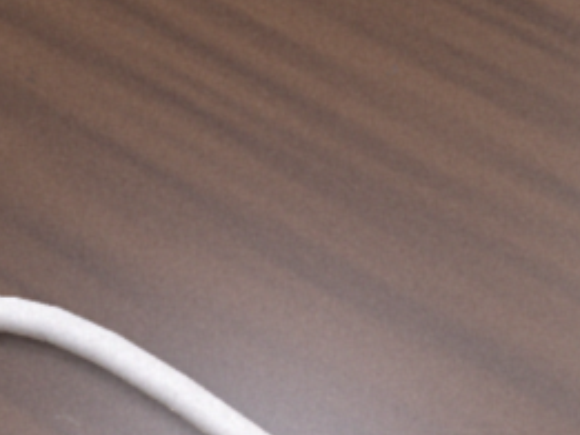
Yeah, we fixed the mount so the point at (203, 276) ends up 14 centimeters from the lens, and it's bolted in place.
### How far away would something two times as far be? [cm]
It works out to 28 centimeters.

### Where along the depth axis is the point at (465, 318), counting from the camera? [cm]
That's 13.3 centimeters.

